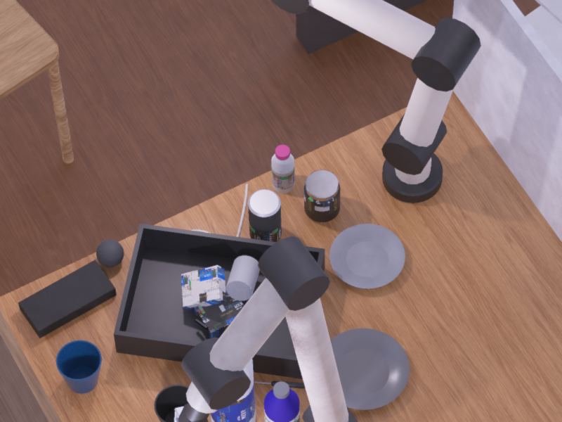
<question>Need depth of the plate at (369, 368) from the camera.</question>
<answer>The depth is 459 cm.</answer>
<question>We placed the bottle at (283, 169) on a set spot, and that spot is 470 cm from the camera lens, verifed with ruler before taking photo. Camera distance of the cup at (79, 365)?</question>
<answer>456 cm.</answer>
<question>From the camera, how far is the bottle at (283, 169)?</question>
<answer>That's 470 cm.</answer>
